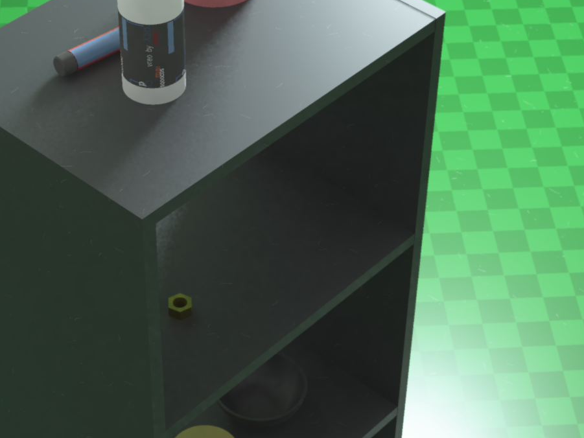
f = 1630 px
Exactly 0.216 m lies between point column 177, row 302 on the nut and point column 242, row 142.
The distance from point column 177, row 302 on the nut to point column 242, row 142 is 0.216 m.
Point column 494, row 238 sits 1.92 m from the camera.
